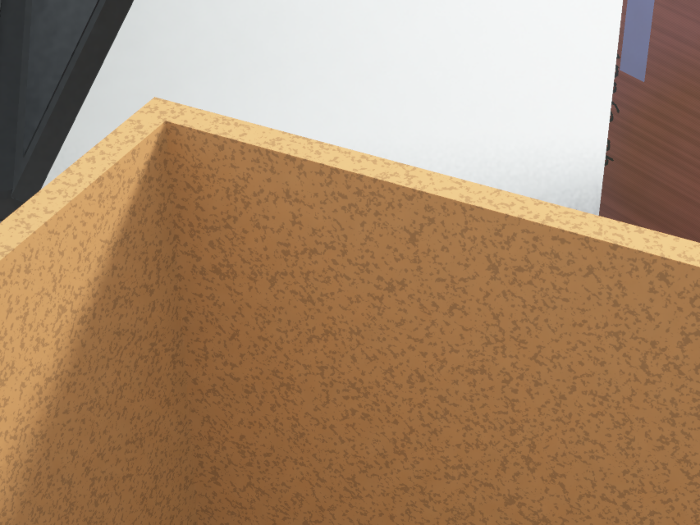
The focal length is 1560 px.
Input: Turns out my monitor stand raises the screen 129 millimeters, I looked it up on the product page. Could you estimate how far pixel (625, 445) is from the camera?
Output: 254 millimeters
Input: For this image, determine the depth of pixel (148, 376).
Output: 282 millimeters
